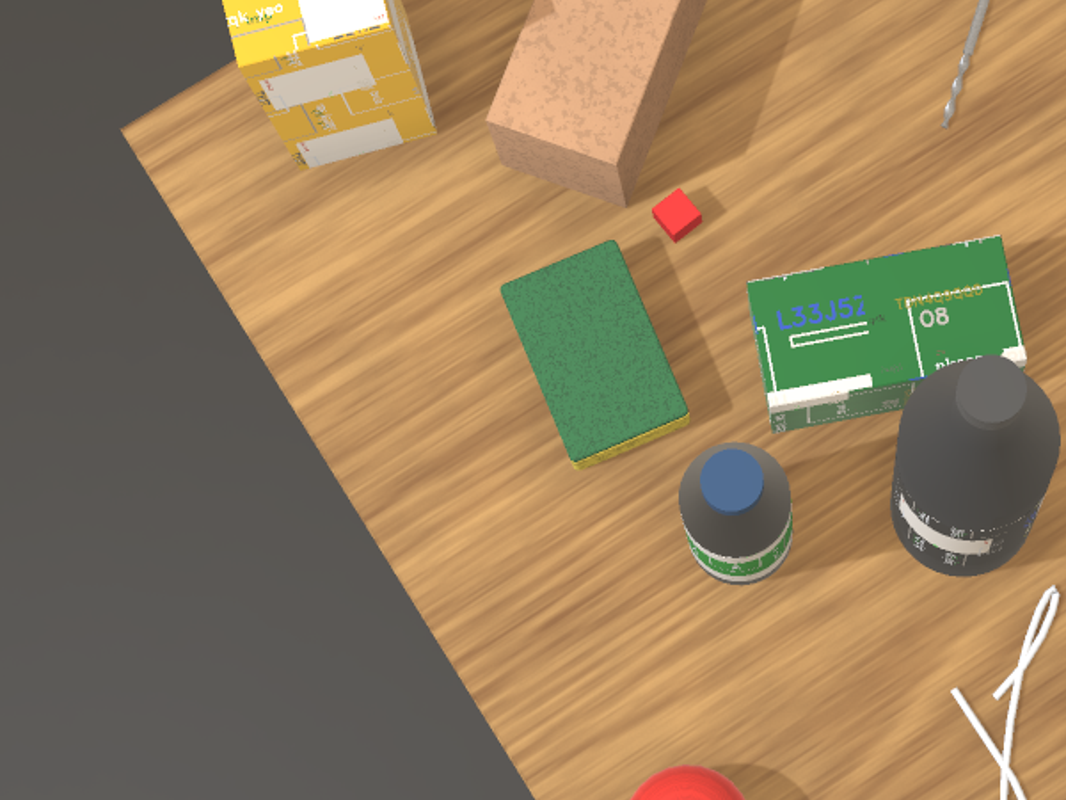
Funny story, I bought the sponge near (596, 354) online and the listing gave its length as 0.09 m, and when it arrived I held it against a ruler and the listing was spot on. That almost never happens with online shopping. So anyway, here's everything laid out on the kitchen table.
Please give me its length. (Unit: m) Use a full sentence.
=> The true length of the sponge near (596, 354), not its pixel size, is 0.09 m.
